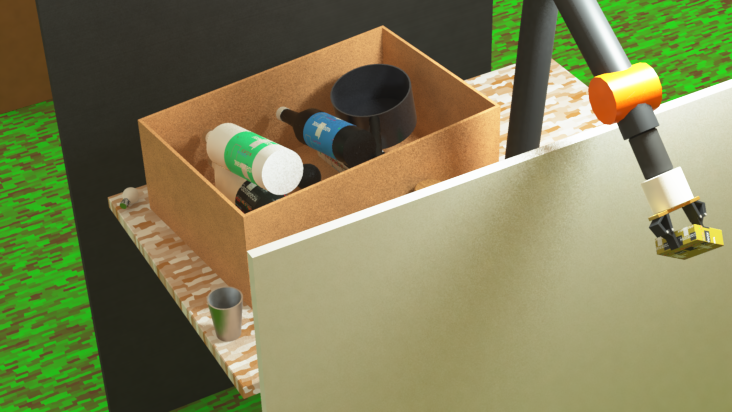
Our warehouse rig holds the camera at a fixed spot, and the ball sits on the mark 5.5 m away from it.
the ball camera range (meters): 5.5
